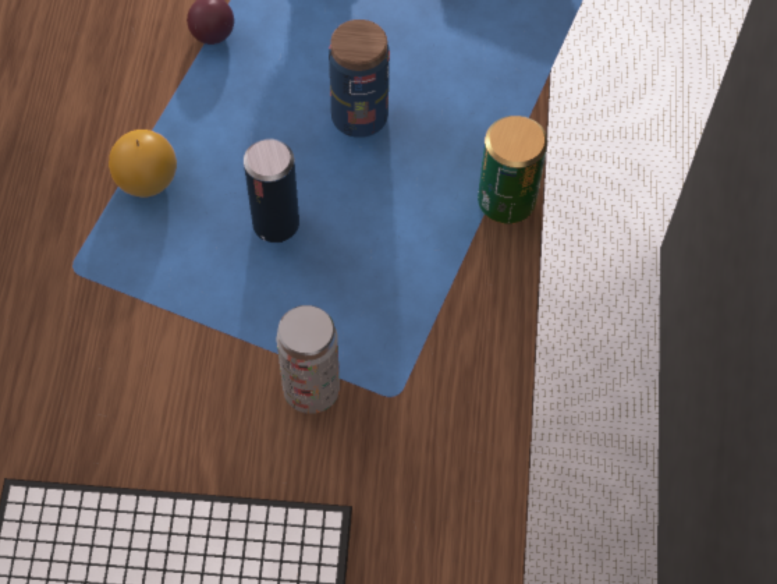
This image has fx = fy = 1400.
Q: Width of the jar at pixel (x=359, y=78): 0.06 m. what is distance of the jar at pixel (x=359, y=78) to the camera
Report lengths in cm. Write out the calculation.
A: True size = 6.0 cm (given)
Edge pixels: (330, 78), (387, 78)
Size in pixels = 387 − 330 = 57 px
Depth = focal length × true size ÷ size in pixels = 1400 × 6.0 ÷ 57 = 147.4 cm
